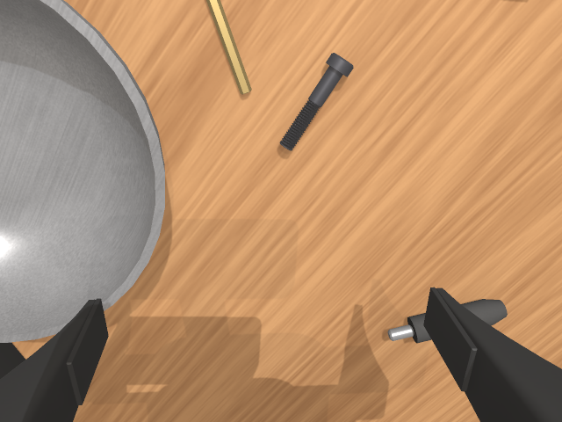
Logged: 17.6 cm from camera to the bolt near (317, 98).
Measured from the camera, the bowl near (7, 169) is 17.6 cm away.
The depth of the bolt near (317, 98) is 17.6 cm.
